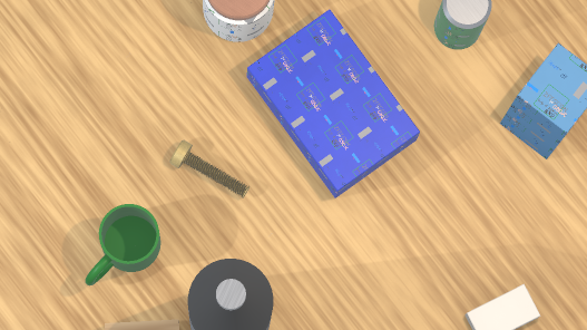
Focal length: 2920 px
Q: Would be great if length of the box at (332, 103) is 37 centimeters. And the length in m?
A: approx. 0.17 meters
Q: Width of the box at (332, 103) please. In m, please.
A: approx. 0.12 meters
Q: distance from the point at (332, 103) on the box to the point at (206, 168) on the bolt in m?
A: approx. 0.16 meters
